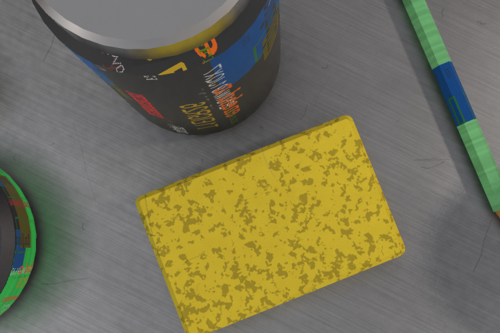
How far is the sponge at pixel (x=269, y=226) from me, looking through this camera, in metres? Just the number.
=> 0.311
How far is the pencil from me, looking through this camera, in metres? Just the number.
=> 0.338
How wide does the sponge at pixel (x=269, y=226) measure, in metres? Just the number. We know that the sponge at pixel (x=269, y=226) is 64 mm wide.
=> 0.064
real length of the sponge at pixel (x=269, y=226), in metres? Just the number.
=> 0.099
